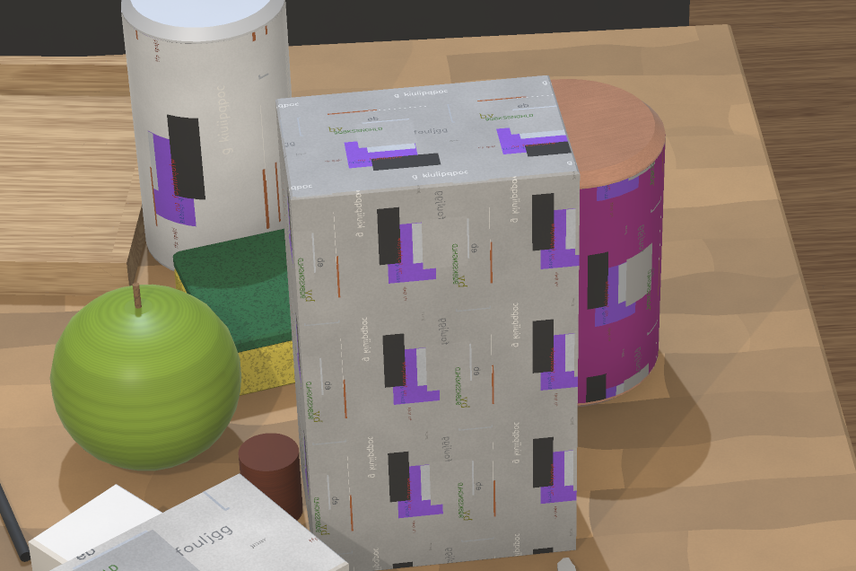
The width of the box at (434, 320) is 98 millimeters.
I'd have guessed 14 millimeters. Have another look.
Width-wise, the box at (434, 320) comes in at 98 millimeters.
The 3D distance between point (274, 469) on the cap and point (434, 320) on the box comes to 105 millimeters.
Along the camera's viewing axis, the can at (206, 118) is 1074 millimeters out.
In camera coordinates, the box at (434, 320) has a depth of 913 millimeters.
